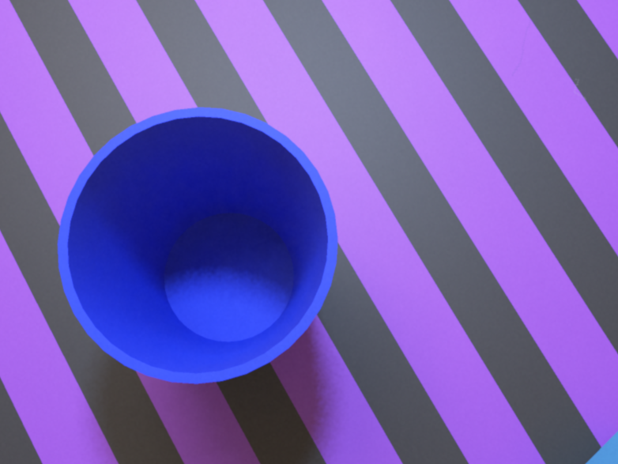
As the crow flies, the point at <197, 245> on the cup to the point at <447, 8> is 155mm.
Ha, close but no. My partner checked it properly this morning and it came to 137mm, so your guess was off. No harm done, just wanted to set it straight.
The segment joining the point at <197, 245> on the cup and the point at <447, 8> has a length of 137mm.
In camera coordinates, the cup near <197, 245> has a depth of 283mm.
